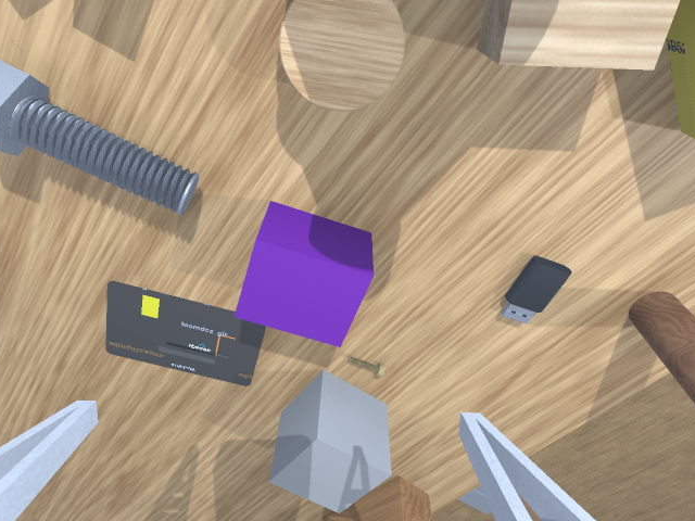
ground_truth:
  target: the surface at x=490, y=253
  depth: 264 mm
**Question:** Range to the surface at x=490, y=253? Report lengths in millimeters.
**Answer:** 264 mm.

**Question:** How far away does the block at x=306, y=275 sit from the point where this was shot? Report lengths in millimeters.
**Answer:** About 223 mm.

